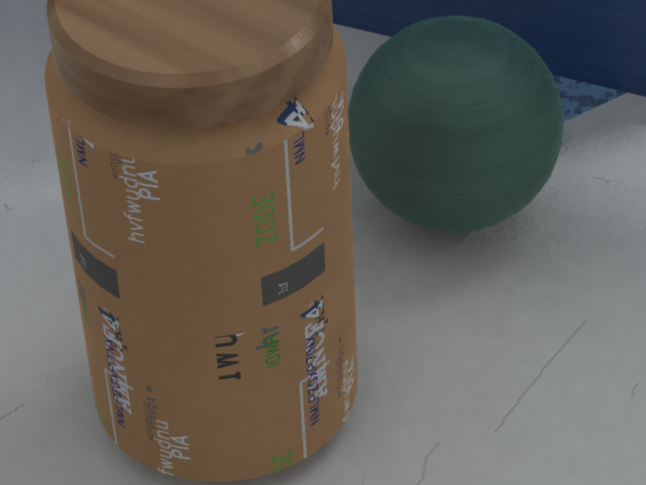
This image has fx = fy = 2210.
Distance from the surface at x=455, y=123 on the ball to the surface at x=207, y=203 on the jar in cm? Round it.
11 cm

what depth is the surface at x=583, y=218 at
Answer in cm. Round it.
59 cm

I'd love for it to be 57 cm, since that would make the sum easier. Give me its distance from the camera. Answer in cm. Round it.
59 cm

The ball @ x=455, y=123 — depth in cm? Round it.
55 cm

